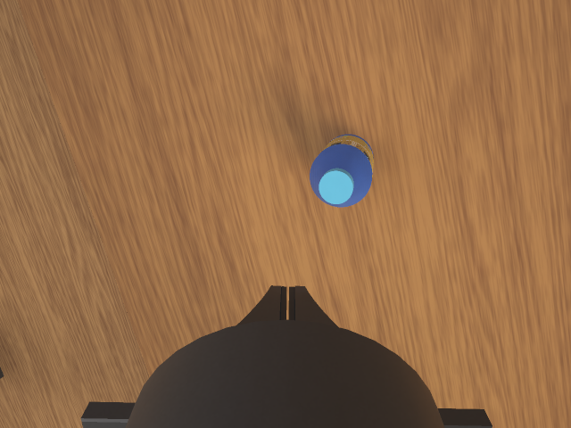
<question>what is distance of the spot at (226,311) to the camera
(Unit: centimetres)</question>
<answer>63.3</answer>
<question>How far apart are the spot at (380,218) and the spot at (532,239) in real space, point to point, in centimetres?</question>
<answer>17.3</answer>
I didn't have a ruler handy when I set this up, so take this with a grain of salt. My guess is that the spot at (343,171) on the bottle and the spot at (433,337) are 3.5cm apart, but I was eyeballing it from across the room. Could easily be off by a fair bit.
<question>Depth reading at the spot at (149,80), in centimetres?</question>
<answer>56.3</answer>
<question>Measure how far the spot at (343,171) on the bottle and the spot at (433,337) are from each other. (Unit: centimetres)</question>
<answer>30.4</answer>
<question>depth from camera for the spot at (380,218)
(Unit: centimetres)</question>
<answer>55.2</answer>
